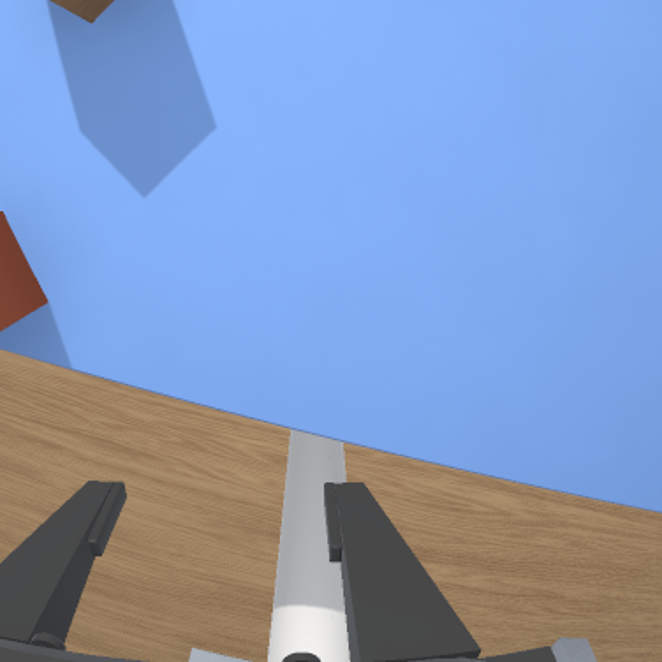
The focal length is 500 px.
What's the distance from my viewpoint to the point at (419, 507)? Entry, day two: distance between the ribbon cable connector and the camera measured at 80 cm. about 125 cm
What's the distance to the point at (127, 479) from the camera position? about 120 cm
